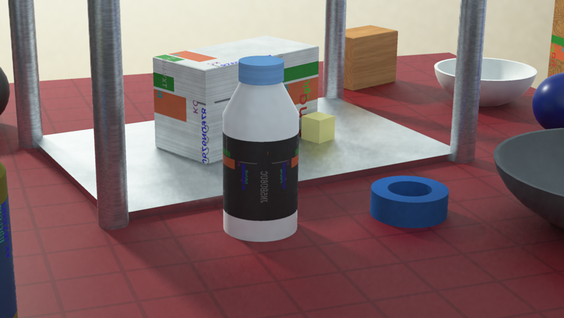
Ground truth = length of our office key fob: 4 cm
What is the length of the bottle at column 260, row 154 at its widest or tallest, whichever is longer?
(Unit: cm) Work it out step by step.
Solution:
Distance from the camera ≈ 65.4 cm
Edge pixels: (261, 55), (261, 241)
Size in pixels = 241 - 55 = 186 px
Focal length ≈ 980 px
Actual size = distance from the camera · size in pixels / focal length = 65.4 · 186 / 980 = 12.4 cm
